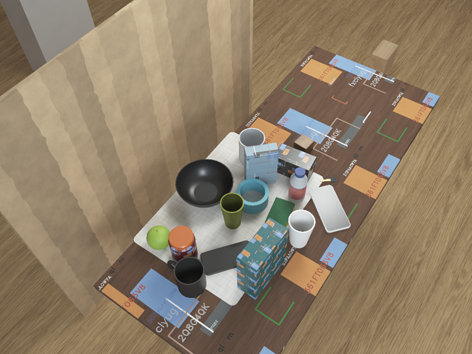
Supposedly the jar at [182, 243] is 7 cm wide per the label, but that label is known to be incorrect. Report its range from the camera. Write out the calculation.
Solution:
True span ≈ 6.9 cm
Endpoints: (169, 246), (195, 240)
Span in the image = √((195 - 169)² + (246 - 240)²) = 27 px
Focal length ≈ 470 px
Depth = focal length × true span / span in the image = 470 × 6.9 / 27 = 120.1 cm
